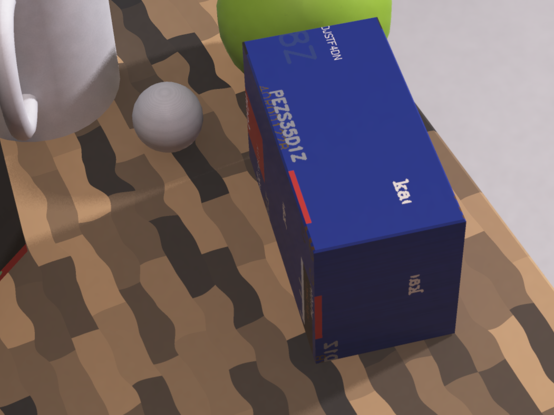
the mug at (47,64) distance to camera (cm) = 66
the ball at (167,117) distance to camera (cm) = 67
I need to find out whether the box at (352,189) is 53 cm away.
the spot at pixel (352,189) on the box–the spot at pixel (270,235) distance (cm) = 9
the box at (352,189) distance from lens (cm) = 57
